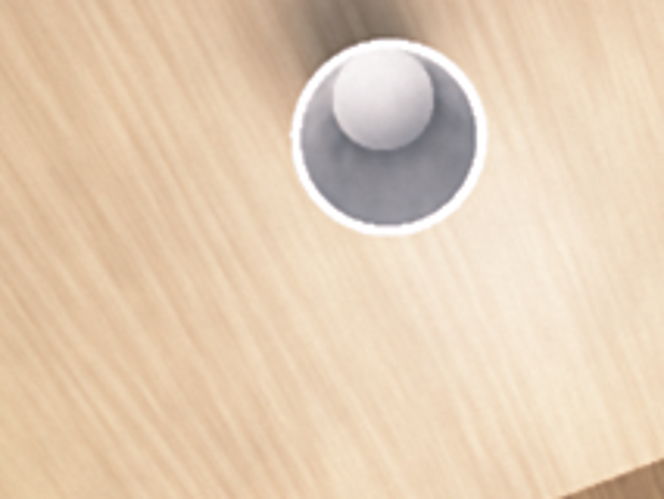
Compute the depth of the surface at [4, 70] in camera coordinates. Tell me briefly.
Approximately 521 millimeters.
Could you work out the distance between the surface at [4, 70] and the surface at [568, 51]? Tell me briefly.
Roughly 289 millimeters in a straight line.
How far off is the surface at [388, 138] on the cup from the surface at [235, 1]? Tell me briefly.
~102 millimeters
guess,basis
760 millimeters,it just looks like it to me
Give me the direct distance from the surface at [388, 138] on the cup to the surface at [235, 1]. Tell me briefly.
They're about 102 millimeters apart.
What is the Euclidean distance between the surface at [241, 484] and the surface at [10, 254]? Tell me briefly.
Around 193 millimeters.
